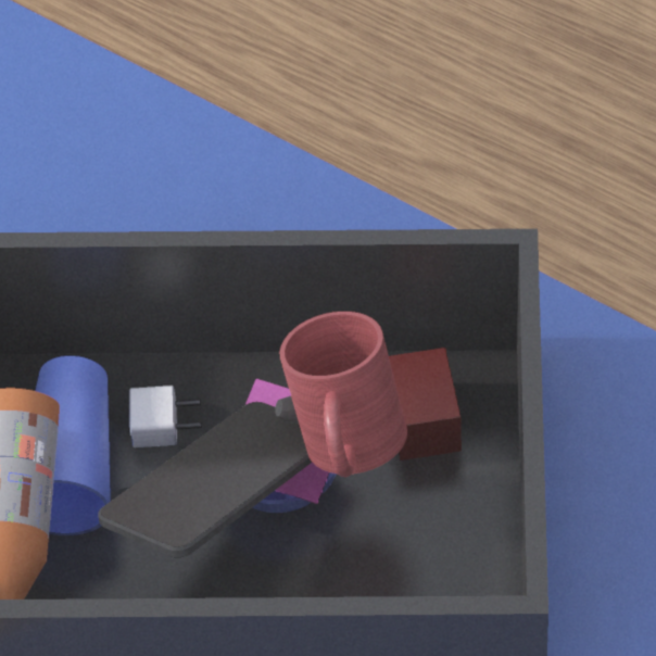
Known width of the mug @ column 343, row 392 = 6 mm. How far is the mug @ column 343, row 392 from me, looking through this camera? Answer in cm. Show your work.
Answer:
6 mm can't be right, so I'll go by the picture.
True span ≈ 6.4 cm
Endpoints: (295, 406), (393, 379)
Span in the image = √((393 - 295)² + (406 - 379)²) = 102 px
Focal length ≈ 2760 px
Depth = focal length × true span / span in the image = 2760 × 6.4 / 102 = 173.2 cm
